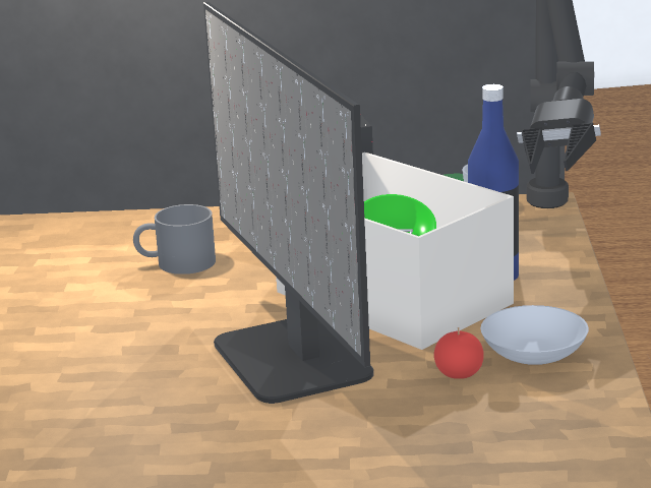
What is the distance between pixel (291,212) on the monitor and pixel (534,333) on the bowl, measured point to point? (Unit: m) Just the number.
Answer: 0.41
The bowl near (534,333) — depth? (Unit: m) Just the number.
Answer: 2.32
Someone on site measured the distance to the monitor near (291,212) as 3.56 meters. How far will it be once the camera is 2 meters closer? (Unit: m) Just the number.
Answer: 1.56
